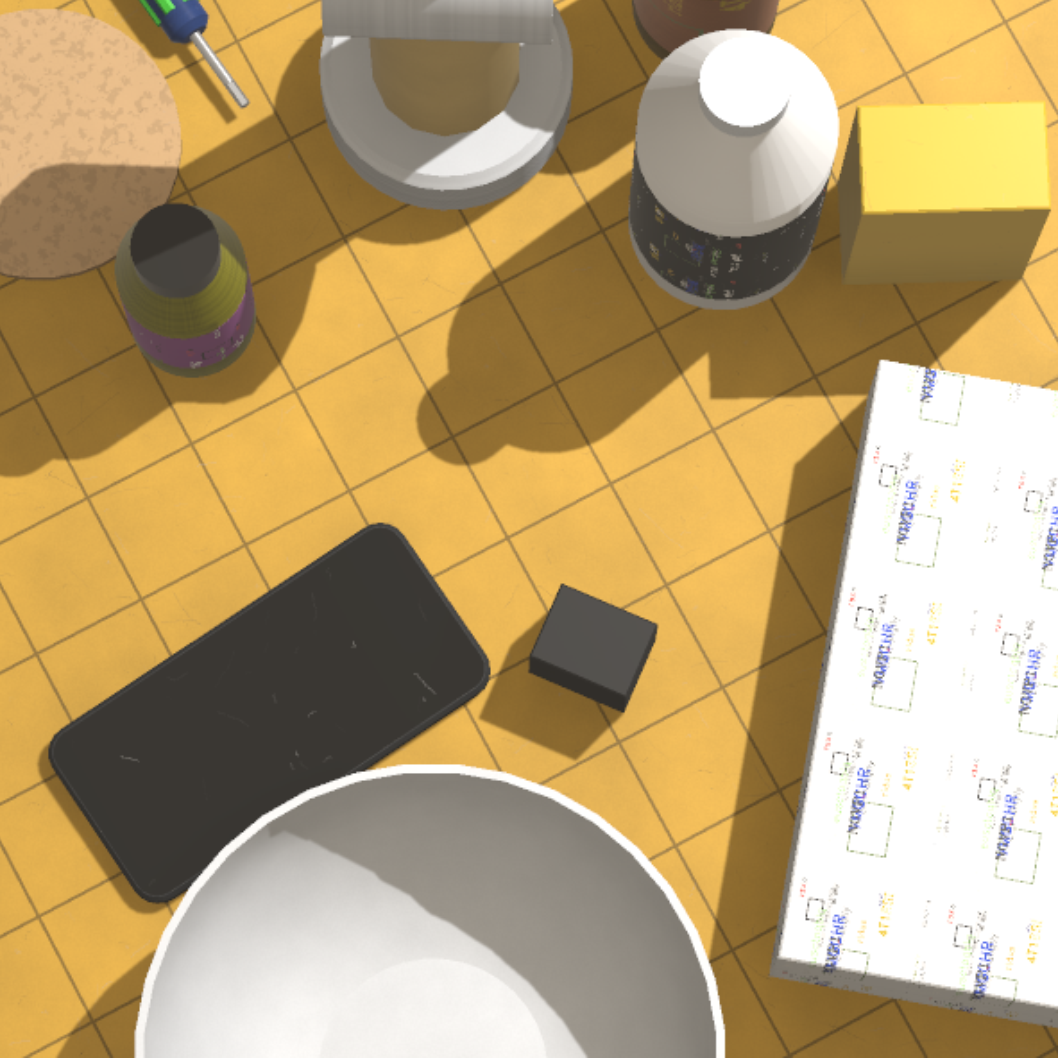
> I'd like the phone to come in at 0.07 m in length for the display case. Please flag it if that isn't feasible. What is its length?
around 0.15 m
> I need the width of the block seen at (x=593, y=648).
around 0.04 m
